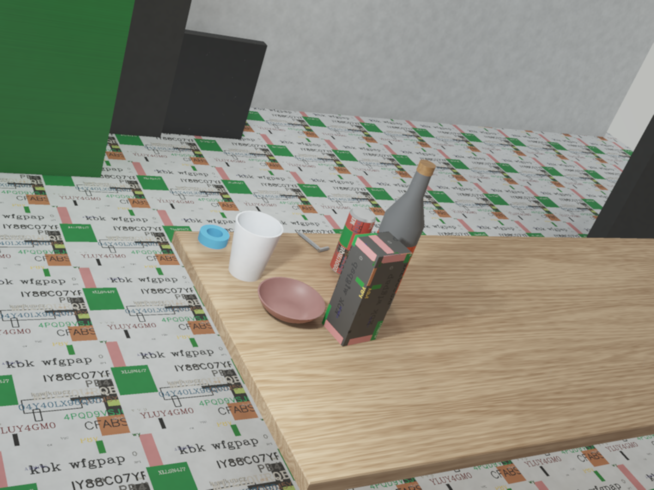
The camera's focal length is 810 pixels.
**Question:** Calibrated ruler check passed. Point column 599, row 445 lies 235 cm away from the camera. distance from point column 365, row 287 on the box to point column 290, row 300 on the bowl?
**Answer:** 15 cm

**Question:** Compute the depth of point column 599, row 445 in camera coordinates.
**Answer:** 235 cm

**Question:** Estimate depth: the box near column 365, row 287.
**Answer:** 109 cm

